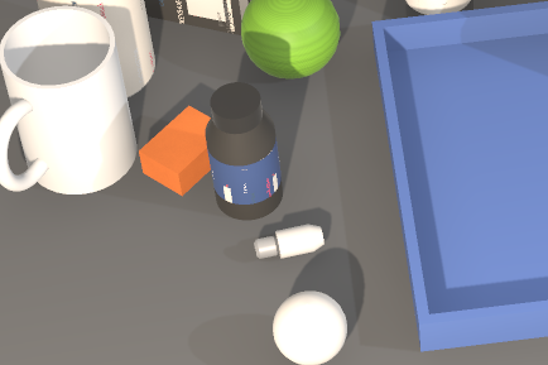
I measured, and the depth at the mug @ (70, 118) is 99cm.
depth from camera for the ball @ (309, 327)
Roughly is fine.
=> ~93cm
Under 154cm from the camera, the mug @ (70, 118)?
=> Yes
